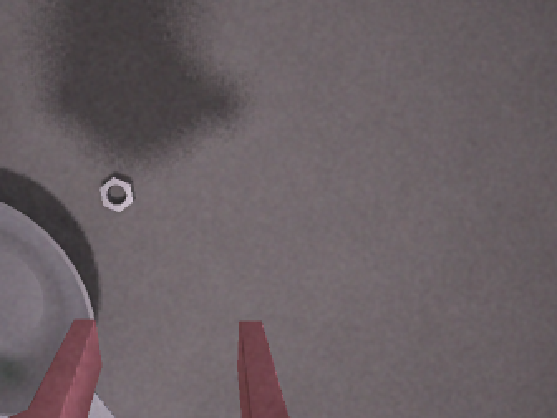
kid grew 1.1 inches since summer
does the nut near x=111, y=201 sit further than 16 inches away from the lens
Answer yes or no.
no
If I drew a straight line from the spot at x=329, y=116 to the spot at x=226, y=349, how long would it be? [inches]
6.8
